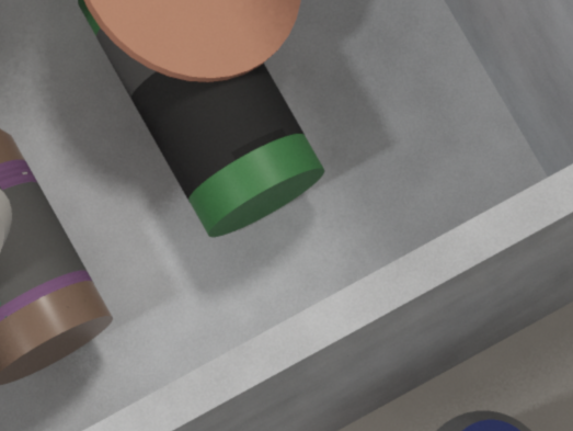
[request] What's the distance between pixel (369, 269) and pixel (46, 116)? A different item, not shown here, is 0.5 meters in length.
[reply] My estimate is 0.14 meters.
